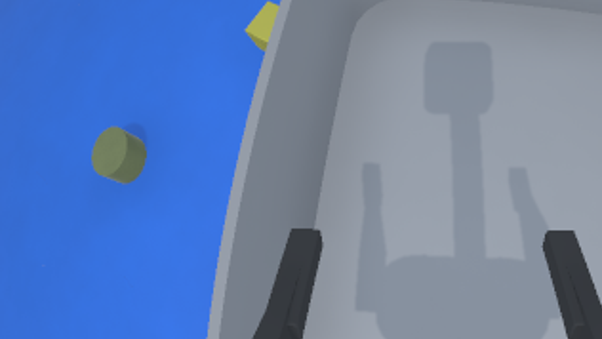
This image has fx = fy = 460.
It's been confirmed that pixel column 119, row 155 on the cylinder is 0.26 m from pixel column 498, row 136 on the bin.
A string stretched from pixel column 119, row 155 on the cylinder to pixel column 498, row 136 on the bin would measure 0.26 m.
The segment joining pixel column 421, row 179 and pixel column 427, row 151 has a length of 0.018 m.
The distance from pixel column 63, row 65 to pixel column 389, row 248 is 0.362 m.
